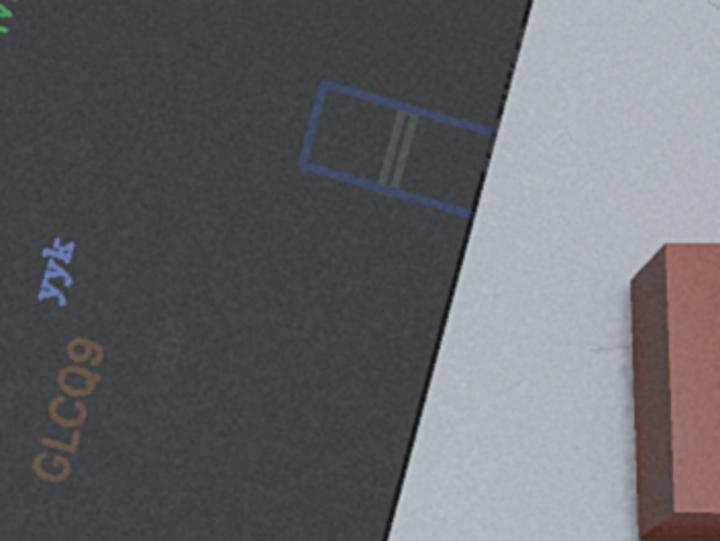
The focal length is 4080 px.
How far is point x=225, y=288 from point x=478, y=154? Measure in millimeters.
34 mm

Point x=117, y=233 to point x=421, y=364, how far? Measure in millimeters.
38 mm

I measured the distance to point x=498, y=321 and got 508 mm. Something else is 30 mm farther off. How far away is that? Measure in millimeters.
538 mm

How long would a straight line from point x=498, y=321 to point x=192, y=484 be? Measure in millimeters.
91 mm

